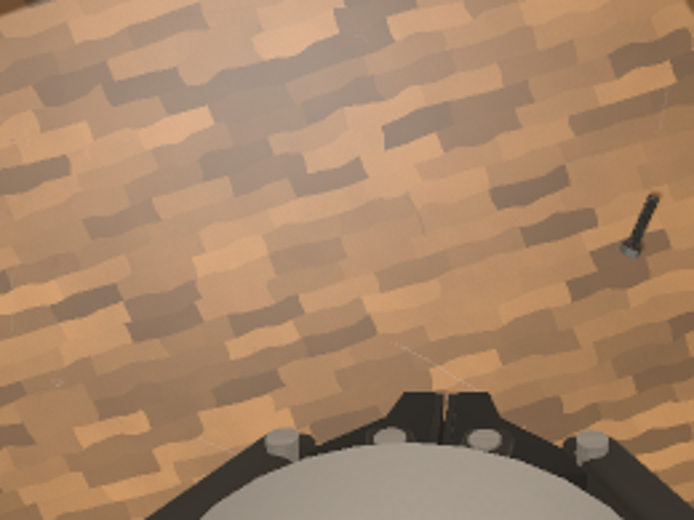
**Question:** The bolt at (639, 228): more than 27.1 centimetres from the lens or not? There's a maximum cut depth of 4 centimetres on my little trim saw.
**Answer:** yes

